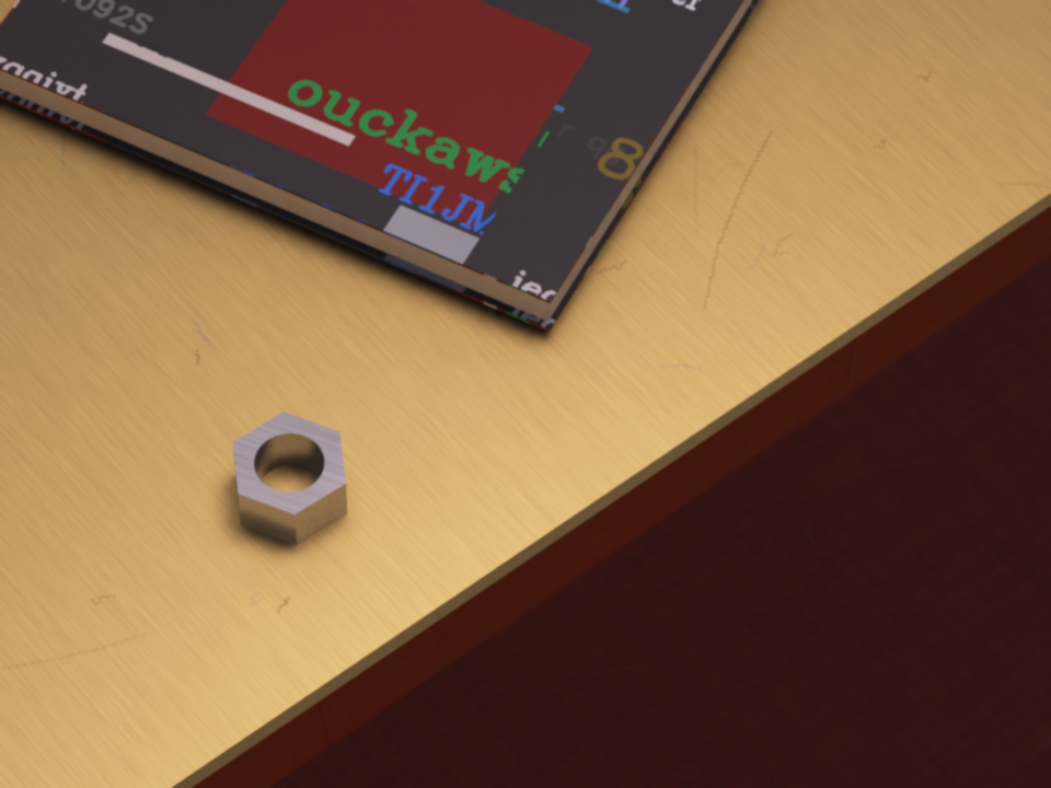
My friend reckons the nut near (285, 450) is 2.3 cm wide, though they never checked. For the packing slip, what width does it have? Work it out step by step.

Distance ≈ 108.3 cm
Opposite edges: (237, 483), (344, 472)
Apparent size = √((344 - 237)² + (483 - 472)²) = 108 px
Focal length ≈ 4580 px
Actual size = distance · apparent size / focal length = 108.3 · 108 / 4580 = 2.6 cm
